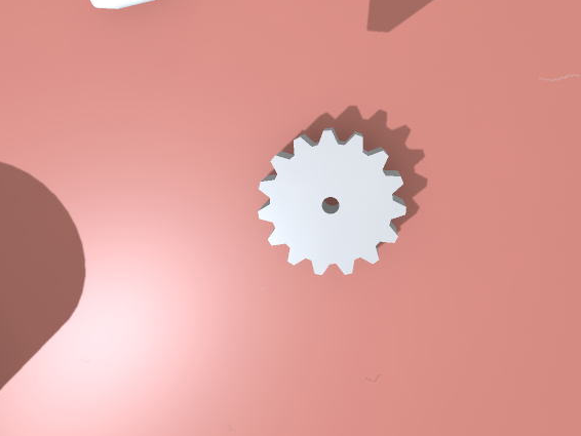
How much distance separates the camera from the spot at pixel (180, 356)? 211 millimetres.
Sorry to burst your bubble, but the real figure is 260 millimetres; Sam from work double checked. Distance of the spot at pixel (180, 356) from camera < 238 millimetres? no
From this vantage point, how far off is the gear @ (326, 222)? 217 millimetres from the camera.
